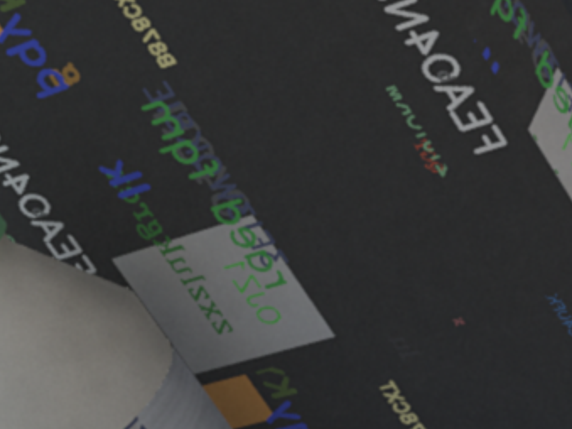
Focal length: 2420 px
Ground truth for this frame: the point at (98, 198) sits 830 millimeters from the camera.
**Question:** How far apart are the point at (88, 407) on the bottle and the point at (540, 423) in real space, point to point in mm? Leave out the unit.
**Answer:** 155

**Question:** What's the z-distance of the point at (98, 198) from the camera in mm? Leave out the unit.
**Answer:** 830

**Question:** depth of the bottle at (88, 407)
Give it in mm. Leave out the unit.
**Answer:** 784

